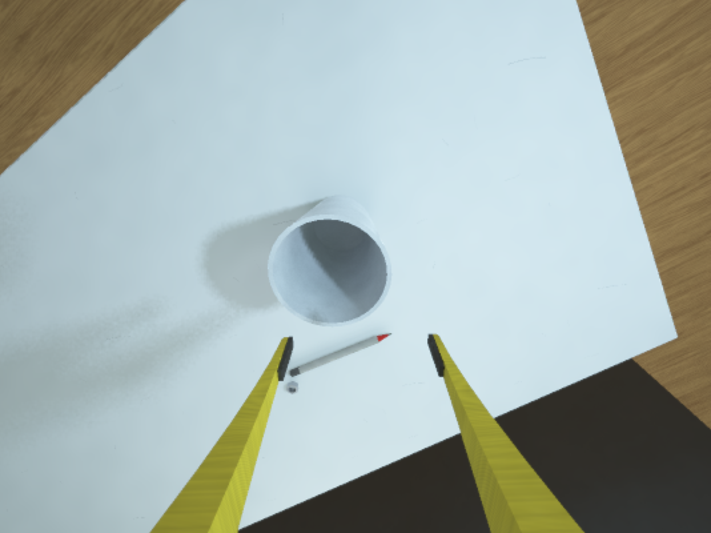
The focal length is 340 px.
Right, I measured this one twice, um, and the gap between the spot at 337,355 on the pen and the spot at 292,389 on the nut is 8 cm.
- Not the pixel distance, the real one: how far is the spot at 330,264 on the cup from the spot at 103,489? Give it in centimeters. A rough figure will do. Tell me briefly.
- I get 51 cm.
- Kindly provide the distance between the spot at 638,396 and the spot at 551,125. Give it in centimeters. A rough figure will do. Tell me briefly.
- It comes to 50 cm.
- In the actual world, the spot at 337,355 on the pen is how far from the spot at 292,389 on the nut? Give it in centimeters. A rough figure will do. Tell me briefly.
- You said it's 8 cm.
